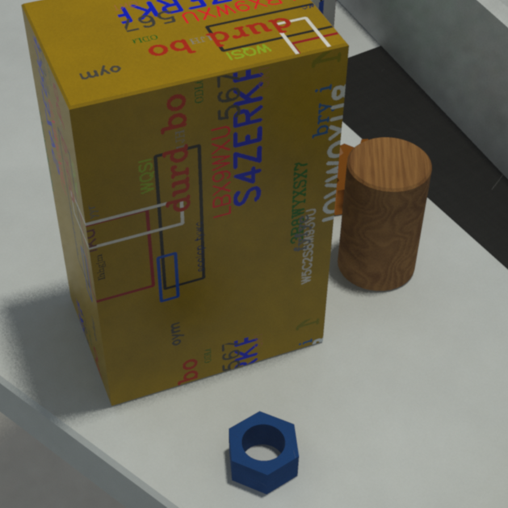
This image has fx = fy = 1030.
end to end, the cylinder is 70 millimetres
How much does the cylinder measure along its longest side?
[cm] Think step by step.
True size: about 7.0 cm (your figure)
Answer: 7.0 cm
